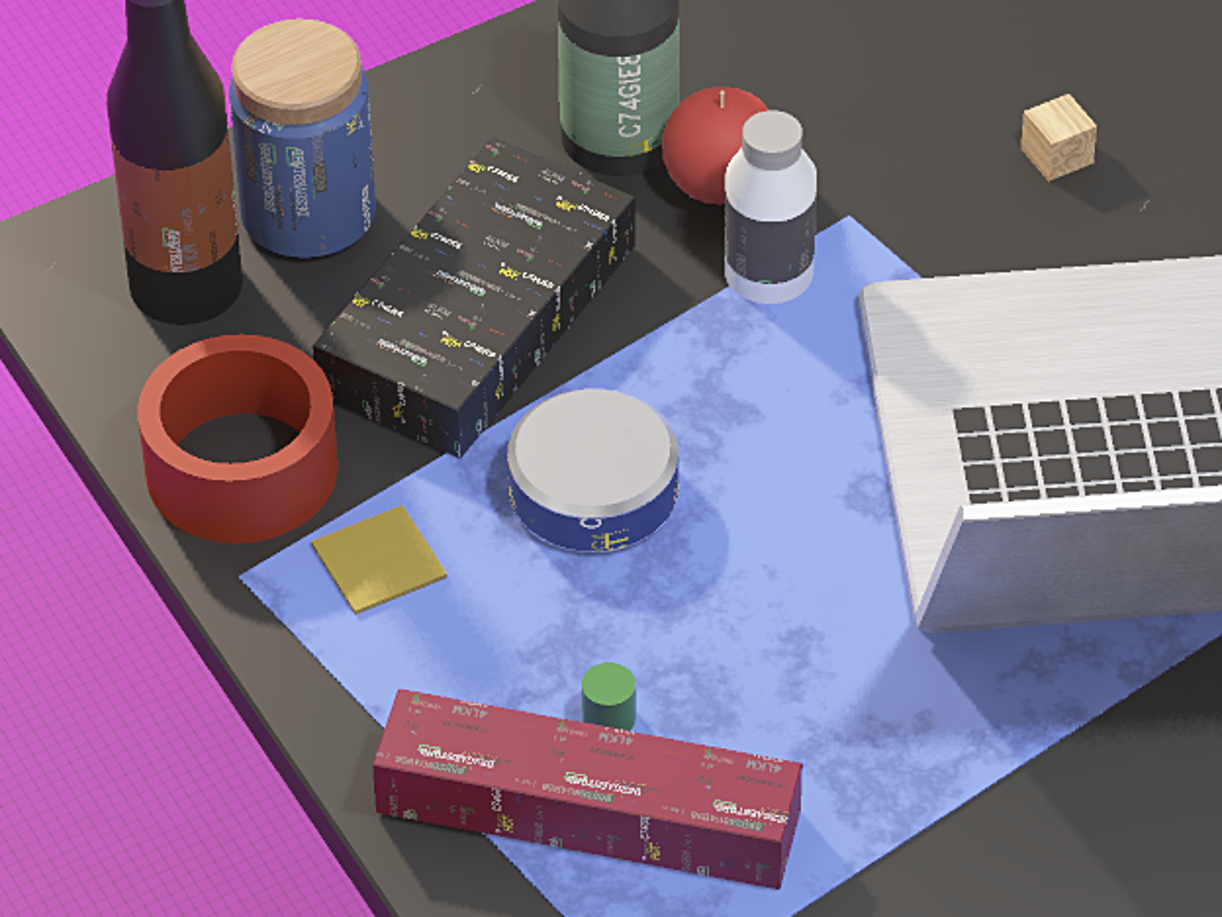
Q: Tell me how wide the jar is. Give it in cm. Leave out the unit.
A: 7
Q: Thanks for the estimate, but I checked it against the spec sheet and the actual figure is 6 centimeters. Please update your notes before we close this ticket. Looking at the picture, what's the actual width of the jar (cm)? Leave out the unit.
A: 6
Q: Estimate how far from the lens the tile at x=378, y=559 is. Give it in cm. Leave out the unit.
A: 199
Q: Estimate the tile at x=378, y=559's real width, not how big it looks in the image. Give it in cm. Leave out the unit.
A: 4
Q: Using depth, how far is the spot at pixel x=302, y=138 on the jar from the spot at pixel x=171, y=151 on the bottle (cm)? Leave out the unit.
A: 7
